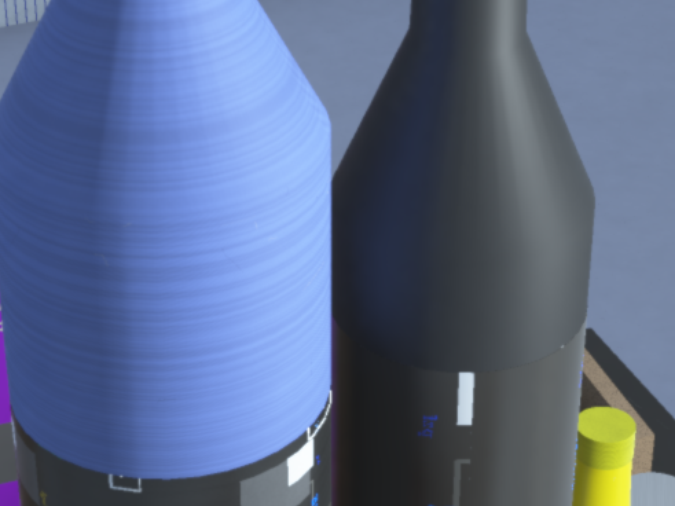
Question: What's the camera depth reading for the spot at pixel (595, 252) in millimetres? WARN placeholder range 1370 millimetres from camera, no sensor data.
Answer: I'd estimate 3301 millimetres.

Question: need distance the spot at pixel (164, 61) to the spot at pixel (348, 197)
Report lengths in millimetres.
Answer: Somewhere around 104 millimetres.

